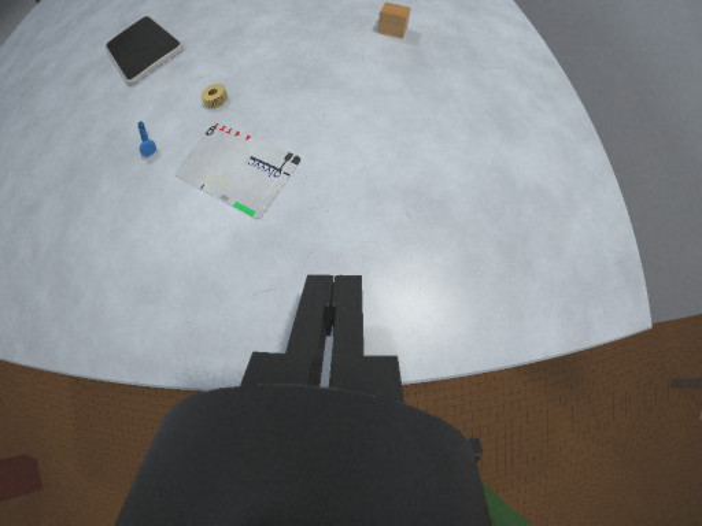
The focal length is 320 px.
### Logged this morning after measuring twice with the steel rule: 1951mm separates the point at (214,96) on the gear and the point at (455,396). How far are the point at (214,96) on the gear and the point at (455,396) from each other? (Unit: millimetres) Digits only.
1951

